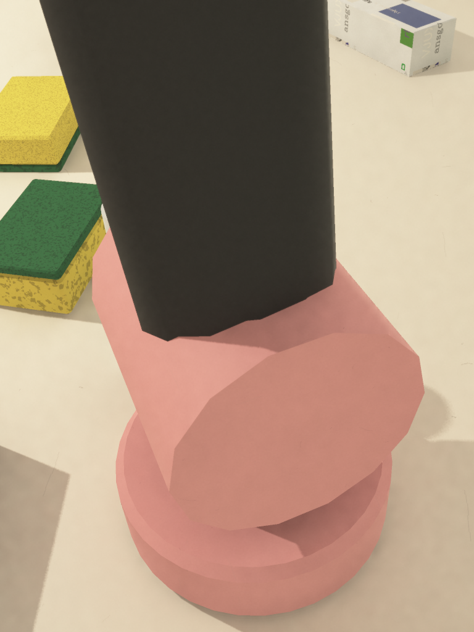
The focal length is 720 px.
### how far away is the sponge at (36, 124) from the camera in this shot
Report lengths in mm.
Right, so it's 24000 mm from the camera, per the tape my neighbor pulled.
24000 mm can't be right. It looks like about 522 mm.

